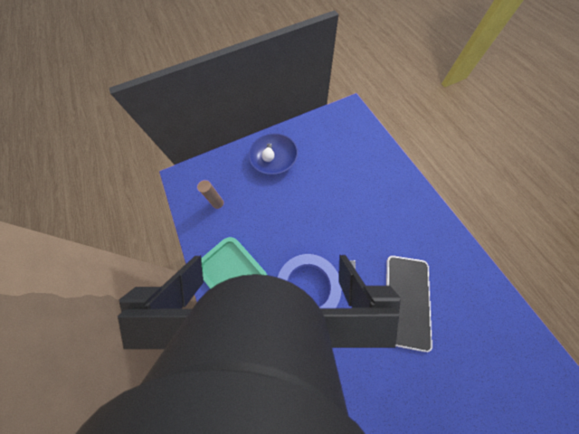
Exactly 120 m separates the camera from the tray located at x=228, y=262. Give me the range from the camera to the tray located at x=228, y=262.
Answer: 120 m can't be right. It looks like about 0.427 m.
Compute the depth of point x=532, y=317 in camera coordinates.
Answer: 0.373 m.
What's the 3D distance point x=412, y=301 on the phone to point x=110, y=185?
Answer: 1.892 m.
